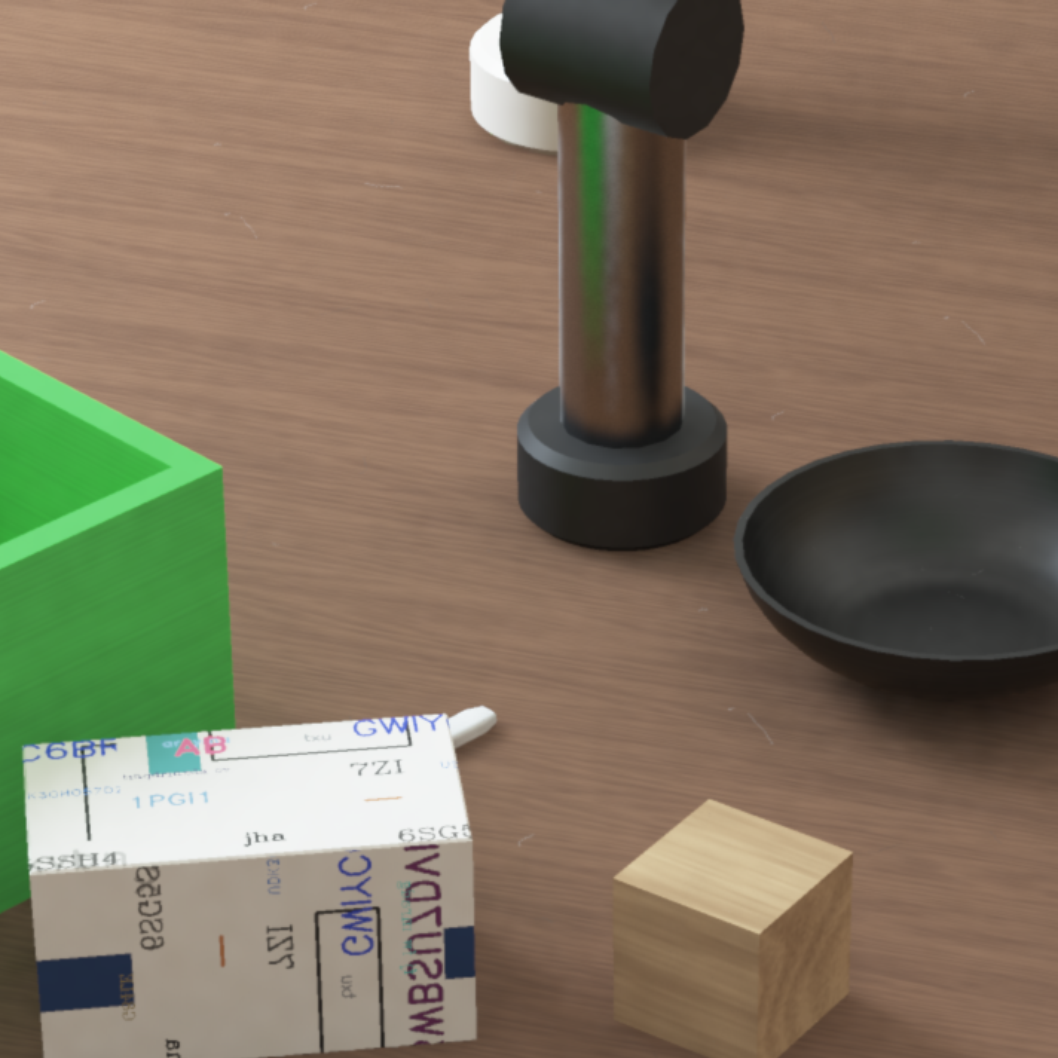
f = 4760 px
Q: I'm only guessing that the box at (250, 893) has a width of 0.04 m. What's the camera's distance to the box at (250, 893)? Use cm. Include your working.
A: Real span ~ 12.7 cm
Opposite edges: (33, 910), (472, 878)
Span in pixels = sqrt((472 - 33)**2 + (910 - 878)**2) = 440 px
Depth = focal length * real span / span in pixels = 4760 * 12.7 / 440 = 137.4 cm
